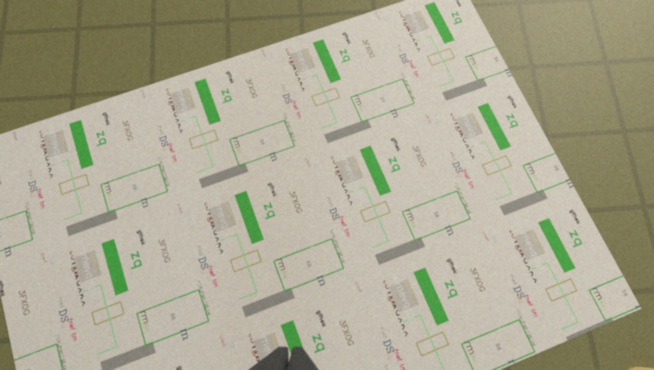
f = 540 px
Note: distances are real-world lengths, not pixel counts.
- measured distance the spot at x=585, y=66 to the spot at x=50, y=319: 0.32 m
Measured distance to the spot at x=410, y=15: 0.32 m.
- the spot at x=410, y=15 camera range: 0.32 m
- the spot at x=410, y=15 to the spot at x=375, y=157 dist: 0.09 m
